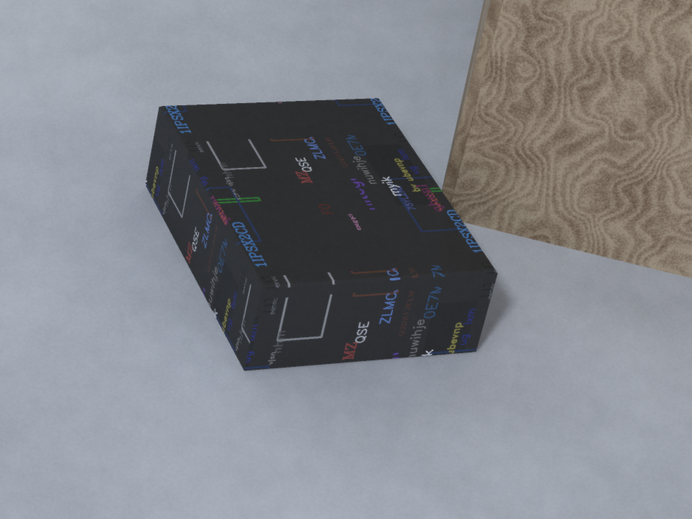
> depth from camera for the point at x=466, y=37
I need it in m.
0.883
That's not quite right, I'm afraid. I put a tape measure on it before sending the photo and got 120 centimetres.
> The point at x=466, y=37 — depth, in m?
1.2
